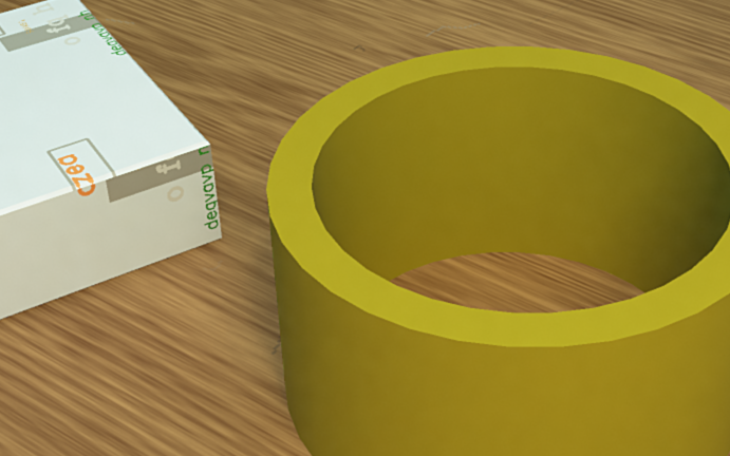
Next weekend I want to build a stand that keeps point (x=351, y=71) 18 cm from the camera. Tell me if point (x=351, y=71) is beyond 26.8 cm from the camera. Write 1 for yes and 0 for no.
1

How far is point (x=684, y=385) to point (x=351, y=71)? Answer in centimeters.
17 cm.

